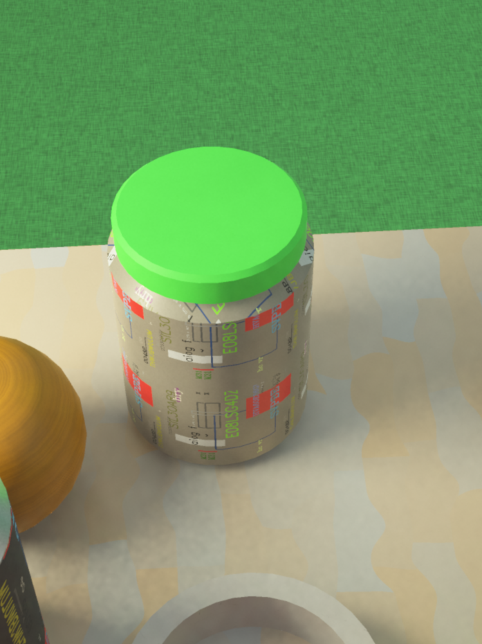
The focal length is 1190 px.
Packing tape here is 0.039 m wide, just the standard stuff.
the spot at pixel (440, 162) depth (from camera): 1.98 m
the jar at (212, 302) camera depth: 0.43 m
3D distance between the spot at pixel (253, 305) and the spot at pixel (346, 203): 1.5 m
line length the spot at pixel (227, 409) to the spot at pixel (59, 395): 0.067 m
